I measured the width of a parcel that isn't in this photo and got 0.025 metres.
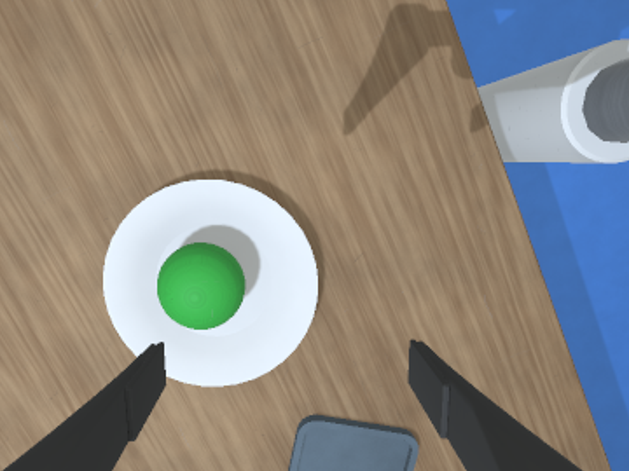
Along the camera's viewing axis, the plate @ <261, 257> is 0.396 metres out.
